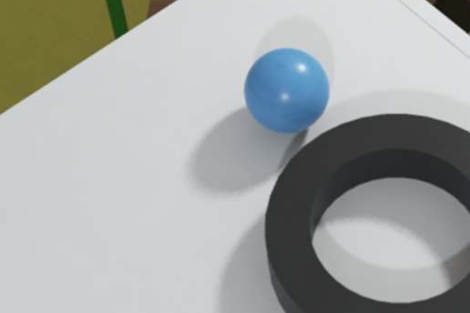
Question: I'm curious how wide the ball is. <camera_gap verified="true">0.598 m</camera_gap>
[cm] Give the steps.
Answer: Distance from the camera = 59.8 cm (given)
Endpoints: (256, 120), (317, 60)
Apparent size = √((317 − 256)² + (120 − 60)²) = 86 px
Focal length ≈ 1320 px
Actual size = distance from the camera × apparent size / focal length = 59.8 × 86 / 1320 = 3.9 cm
